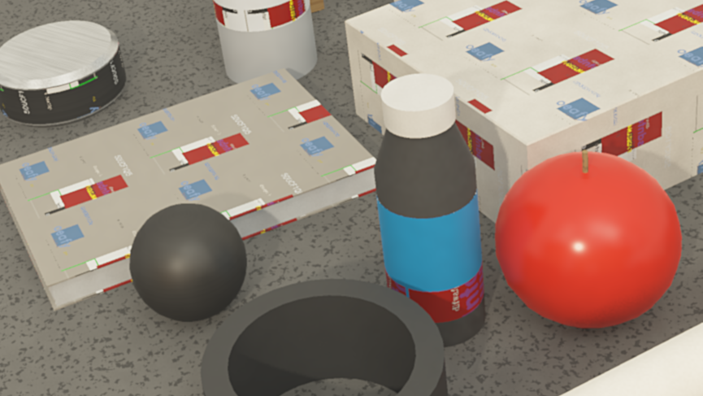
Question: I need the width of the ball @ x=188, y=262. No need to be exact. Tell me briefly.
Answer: Approximately 6 cm.

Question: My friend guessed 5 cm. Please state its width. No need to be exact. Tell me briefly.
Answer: Something like 6 cm.

